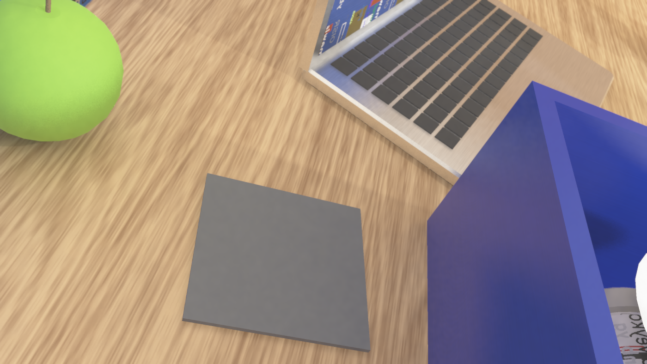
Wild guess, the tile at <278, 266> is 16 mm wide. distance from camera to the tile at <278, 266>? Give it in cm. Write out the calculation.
True span ≈ 9.6 cm
Opposite edges: (194, 247), (364, 275)
Span in the image = √((364 − 194)² + (275 − 247)²) = 172 px
Focal length ≈ 610 px
Distance = focal length × true span ÷ span in the image = 610 × 9.6 ÷ 172 = 34.0 cm
